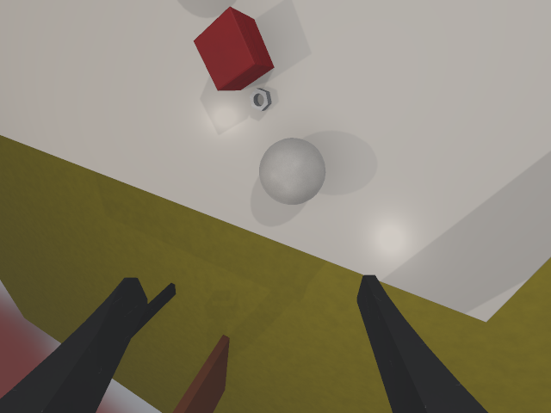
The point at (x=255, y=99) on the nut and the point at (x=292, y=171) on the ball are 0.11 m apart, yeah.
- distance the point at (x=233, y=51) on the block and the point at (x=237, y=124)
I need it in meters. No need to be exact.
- approx. 0.09 m
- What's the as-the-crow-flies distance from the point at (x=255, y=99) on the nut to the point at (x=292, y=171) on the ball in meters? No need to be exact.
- 0.11 m
